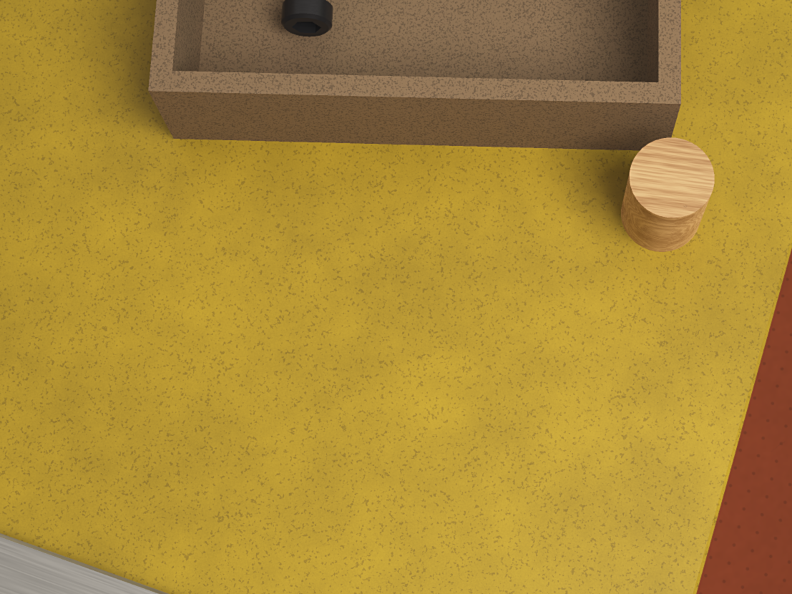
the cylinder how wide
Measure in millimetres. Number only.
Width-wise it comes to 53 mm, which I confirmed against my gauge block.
53
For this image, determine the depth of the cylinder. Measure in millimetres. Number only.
1064
